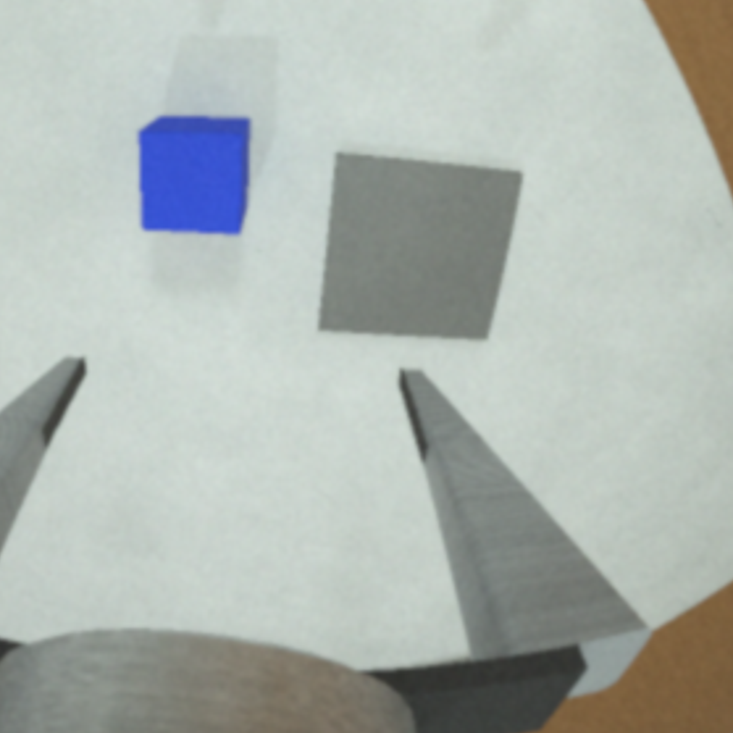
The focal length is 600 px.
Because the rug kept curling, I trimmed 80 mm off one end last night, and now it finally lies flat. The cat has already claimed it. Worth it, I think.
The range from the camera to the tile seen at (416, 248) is 269 mm.
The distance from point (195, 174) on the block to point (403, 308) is 121 mm.
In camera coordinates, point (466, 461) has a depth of 141 mm.
